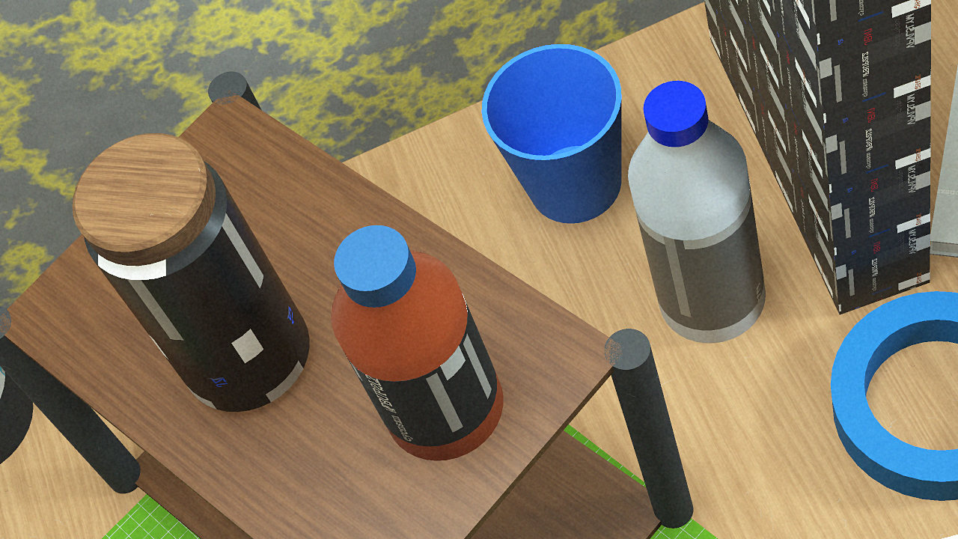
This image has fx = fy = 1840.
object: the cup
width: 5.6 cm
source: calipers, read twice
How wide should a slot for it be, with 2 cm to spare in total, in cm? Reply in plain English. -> It works out to 7.6 cm.
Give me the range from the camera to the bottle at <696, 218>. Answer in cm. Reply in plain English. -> The depth of the bottle at <696, 218> is 69.9 cm.
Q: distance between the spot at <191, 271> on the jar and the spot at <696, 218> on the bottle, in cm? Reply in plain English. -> Between the spot at <191, 271> on the jar and the spot at <696, 218> on the bottle, the distance is 21.6 cm.
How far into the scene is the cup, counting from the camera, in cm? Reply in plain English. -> The z-distance from the camera to the cup is 83.2 cm.
